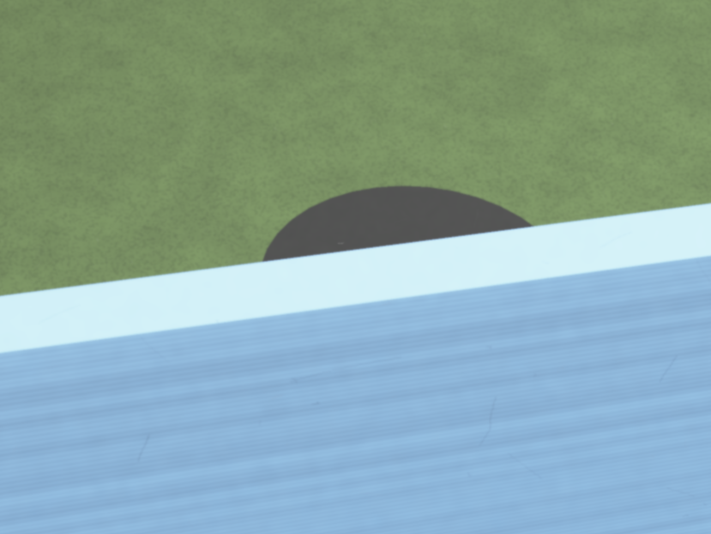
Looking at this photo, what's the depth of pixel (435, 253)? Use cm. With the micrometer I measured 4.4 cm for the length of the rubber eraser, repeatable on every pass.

16 cm from the camera.

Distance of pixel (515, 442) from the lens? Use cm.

17 cm, roughly.

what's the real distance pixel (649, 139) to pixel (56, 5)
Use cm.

73 cm

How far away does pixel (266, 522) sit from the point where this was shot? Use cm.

Pixel (266, 522) sits about 17 cm away.

